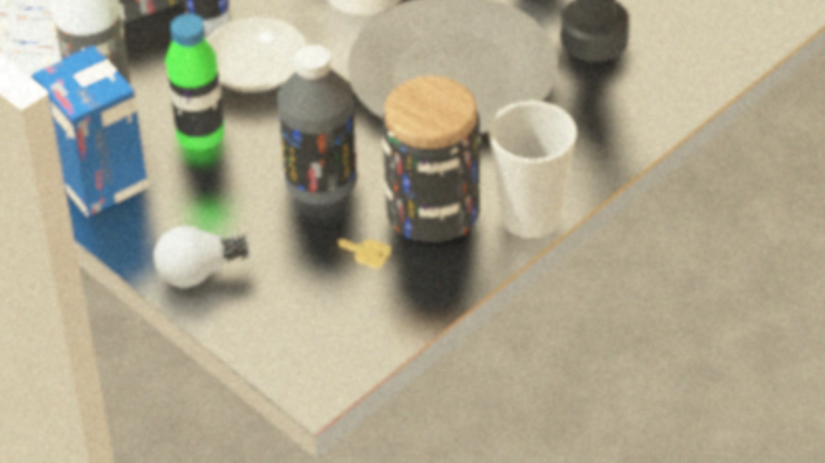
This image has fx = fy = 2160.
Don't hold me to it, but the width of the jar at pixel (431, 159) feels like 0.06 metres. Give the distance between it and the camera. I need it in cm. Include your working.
True size ≈ 8.3 cm
Endpoints: (385, 159), (479, 159)
Apparent size = 479 - 385 = 94 px
Distance from the camera = focal length · true size / apparent size = 2160 · 8.3 / 94 = 190.7 cm
